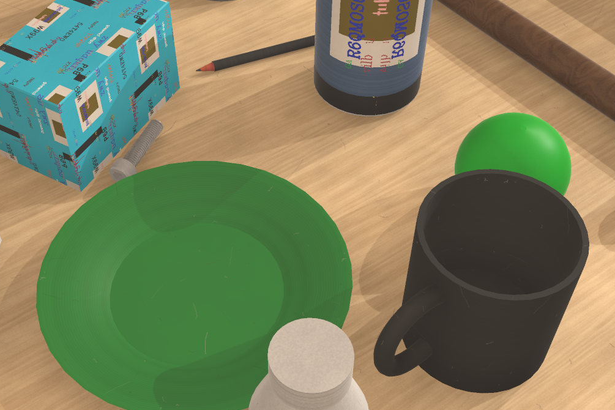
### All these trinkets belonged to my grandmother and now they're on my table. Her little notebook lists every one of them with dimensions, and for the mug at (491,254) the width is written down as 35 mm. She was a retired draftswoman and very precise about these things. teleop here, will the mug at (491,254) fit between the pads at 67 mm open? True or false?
True.

